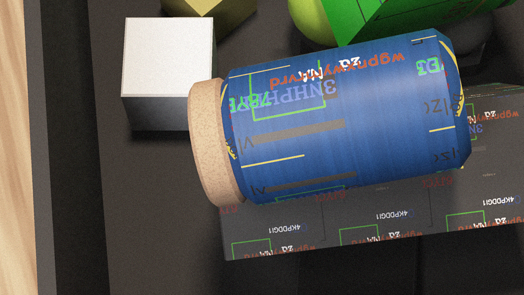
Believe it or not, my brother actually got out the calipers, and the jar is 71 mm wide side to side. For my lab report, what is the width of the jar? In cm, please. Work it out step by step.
Real size ≈ 7.1 cm (your figure)
There's nothing to calculate: the width is 7.1 cm.
